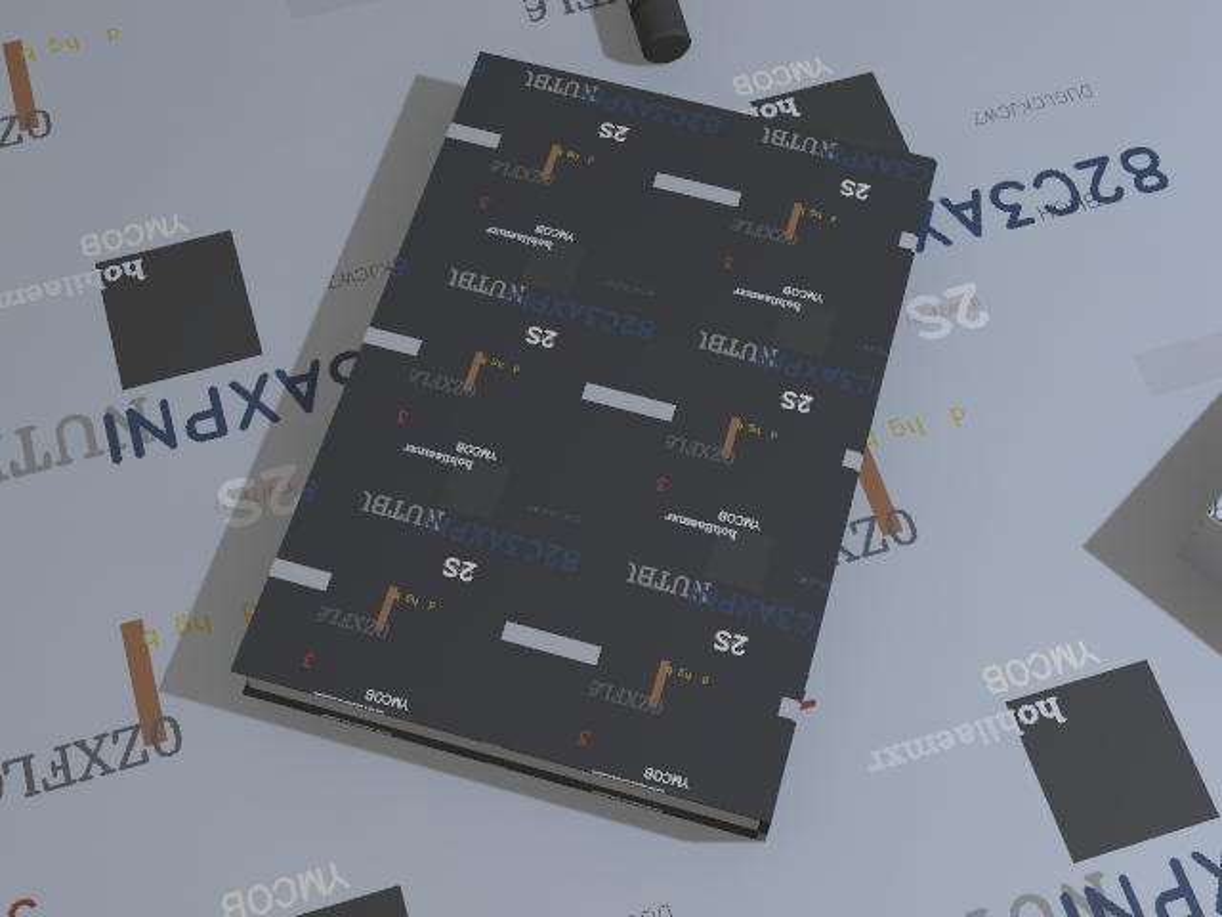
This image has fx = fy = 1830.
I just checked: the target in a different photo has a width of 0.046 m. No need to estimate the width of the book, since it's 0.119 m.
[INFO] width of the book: 0.119 m.
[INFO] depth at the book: 0.419 m.
